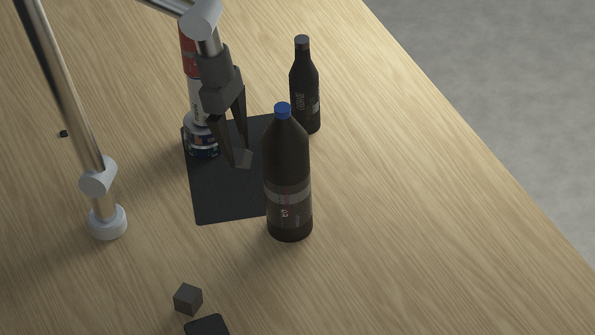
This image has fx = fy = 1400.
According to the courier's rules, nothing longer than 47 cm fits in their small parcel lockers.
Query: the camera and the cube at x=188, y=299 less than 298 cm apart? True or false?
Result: true
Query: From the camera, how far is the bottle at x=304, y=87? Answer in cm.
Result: 278 cm
